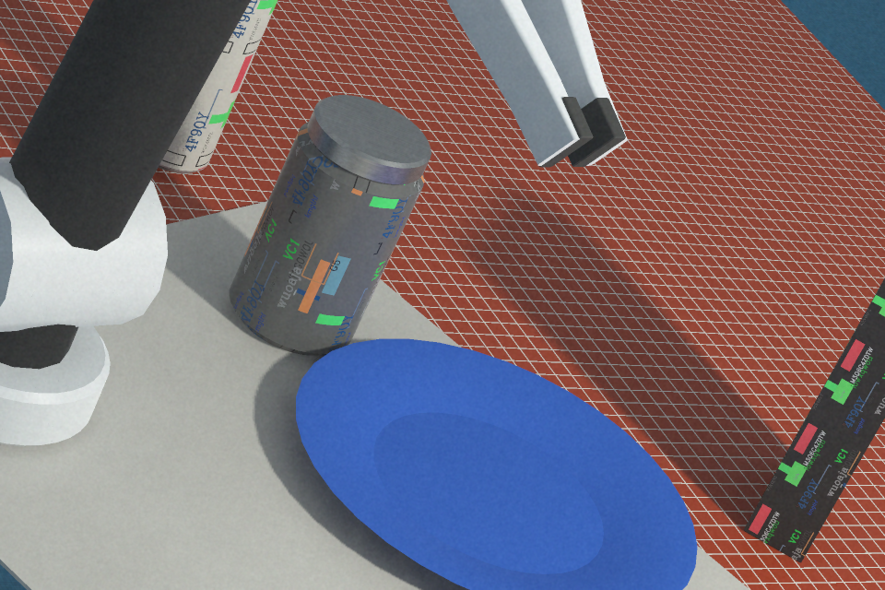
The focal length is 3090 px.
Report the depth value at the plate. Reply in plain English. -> The plate sits about 1.74m away.
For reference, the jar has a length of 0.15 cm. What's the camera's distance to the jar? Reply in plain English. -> Depth: 1.72m.
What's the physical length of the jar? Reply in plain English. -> Roughly 0.15m. The 0.15 cm figure must have the wrong number or unit.
